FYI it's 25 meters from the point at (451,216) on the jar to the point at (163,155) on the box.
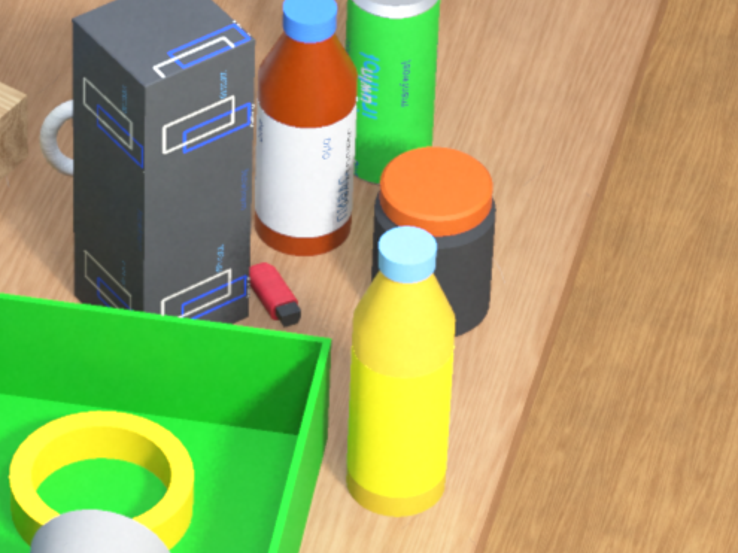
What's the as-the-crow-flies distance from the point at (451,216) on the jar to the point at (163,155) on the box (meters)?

I think there's been a mix-up: it looks like 0.17 meters, not 25 meters.

